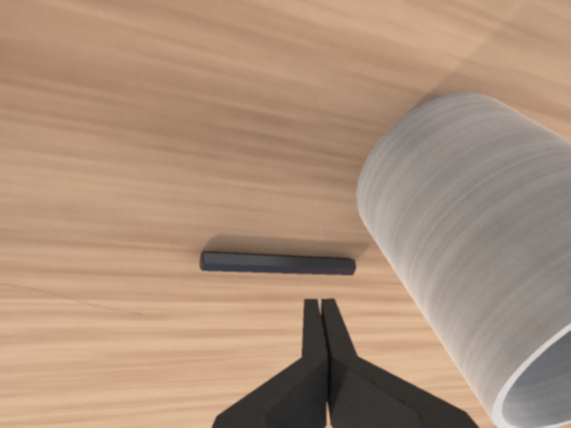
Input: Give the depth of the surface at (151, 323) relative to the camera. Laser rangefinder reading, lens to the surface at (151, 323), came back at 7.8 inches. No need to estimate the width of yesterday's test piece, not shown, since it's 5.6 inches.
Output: The camera is 7.8 inches from the surface at (151, 323).
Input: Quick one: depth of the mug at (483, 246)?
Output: 4.5 inches.
